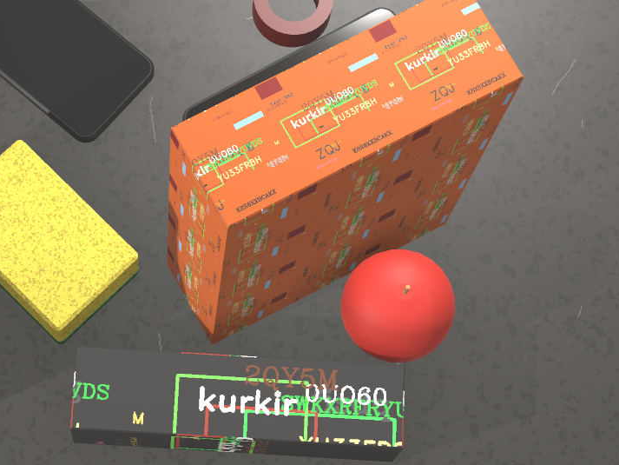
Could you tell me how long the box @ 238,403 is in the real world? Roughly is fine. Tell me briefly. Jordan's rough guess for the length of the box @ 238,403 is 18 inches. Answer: The true length of the box @ 238,403, not its pixel size, is 7 inches.
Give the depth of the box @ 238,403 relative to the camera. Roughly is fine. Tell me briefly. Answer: The depth of the box @ 238,403 is 38 inches.
